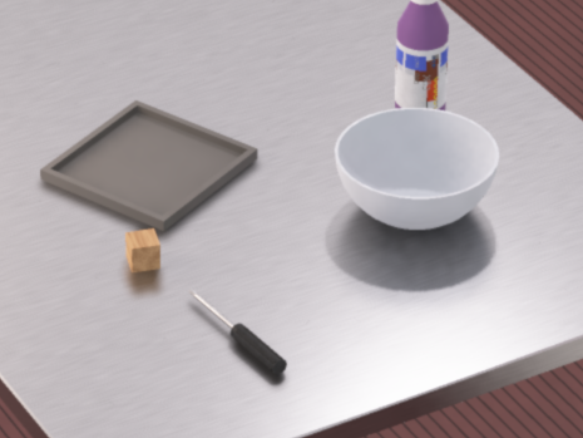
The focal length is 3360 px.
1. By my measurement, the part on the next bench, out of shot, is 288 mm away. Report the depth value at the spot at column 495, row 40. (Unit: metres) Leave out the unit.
5.25
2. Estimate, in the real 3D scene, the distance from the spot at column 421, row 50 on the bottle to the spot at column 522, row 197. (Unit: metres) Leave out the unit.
0.19
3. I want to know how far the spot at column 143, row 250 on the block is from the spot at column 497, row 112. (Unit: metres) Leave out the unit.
0.47
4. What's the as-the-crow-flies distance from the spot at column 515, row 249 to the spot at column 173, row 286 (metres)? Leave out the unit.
0.35
